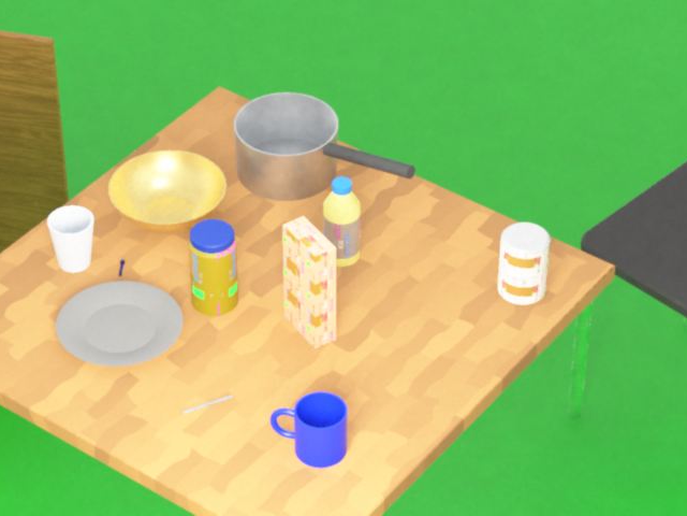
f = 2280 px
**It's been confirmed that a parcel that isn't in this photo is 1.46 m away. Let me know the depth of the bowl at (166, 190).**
Its depth is about 3.72 m.

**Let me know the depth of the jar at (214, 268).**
It's roughly 3.43 m from the lens.

